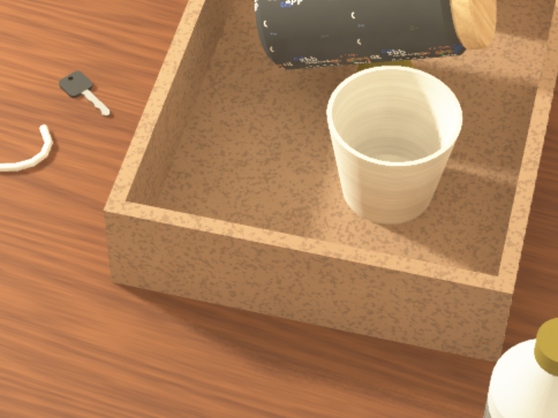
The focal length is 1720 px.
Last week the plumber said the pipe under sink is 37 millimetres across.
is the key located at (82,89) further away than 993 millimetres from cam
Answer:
Yes.
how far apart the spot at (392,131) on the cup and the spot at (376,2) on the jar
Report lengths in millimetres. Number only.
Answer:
96
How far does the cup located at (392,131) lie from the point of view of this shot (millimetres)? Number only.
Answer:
1192
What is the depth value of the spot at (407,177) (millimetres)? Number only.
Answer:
1118
